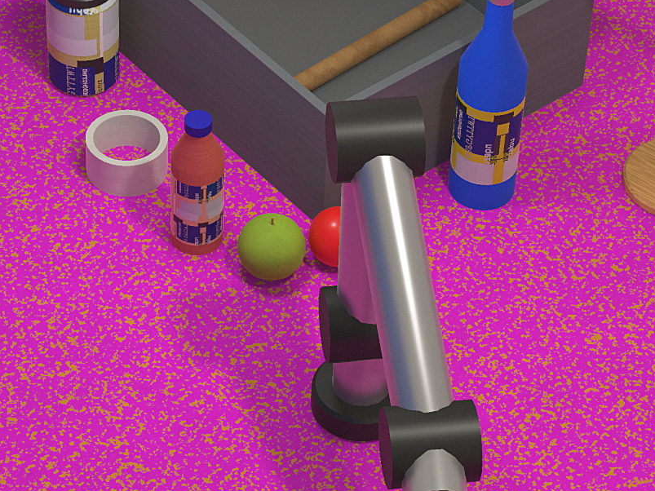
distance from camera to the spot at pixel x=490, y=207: 3.5 m.
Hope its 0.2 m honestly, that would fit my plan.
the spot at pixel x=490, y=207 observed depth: 3.5 m.
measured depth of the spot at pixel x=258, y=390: 3.2 m.
